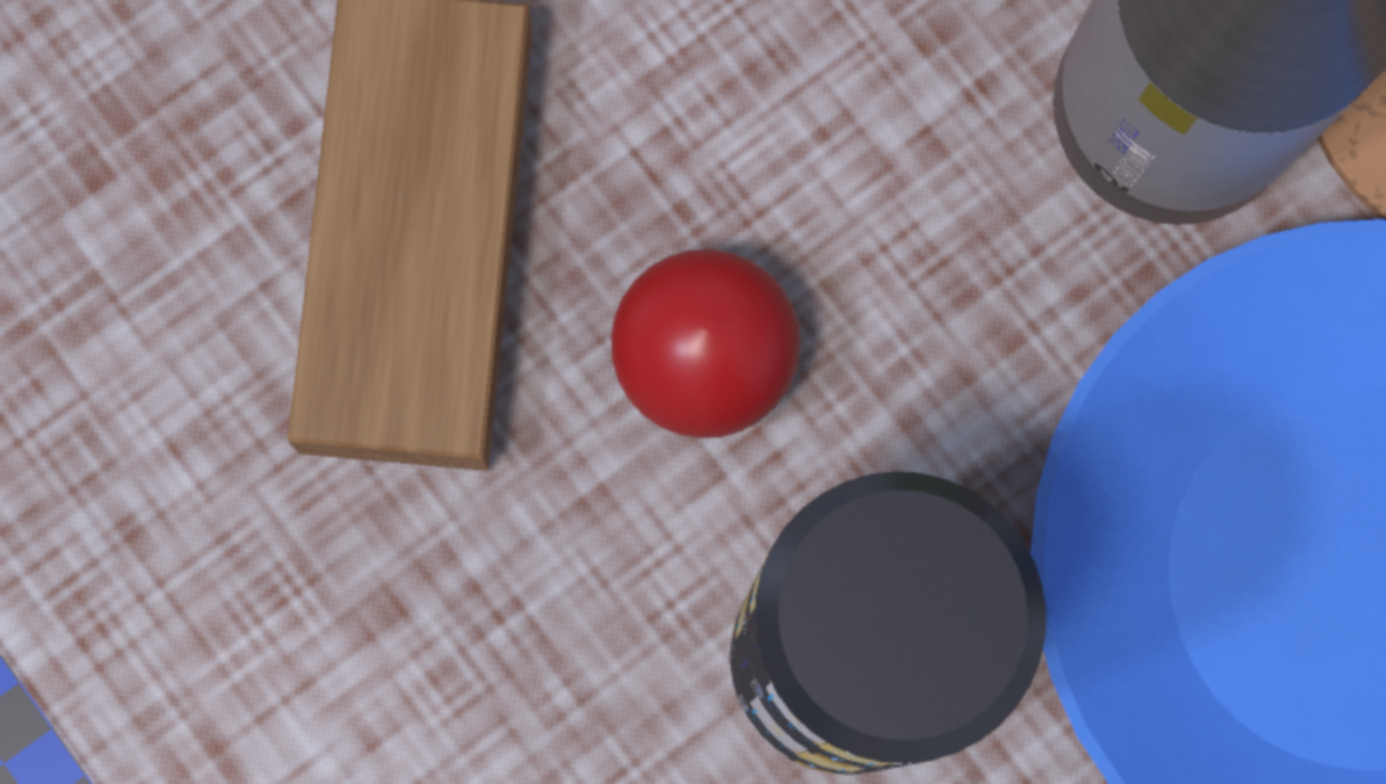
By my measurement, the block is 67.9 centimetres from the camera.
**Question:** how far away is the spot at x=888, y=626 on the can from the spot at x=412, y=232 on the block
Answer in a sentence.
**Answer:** I get 19.9 centimetres.

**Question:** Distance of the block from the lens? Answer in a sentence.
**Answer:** It's 67.9 centimetres, as stated.

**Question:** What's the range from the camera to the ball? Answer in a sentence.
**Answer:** It's 65.4 centimetres away.

